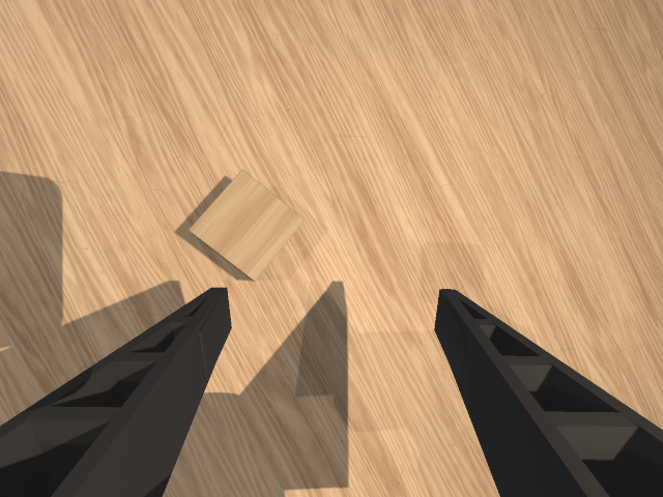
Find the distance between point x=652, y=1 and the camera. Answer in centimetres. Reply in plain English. Roughly 32.2 centimeters.
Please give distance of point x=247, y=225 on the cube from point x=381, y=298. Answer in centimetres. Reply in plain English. About 10.5 centimeters, straight-line.
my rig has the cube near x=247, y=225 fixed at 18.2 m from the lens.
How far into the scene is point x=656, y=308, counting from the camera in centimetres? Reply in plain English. I'd estimate 29.5 centimeters.
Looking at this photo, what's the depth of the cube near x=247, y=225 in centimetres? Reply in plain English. Roughly 18.2 centimeters. The 18.2 m figure must have the wrong number or unit.
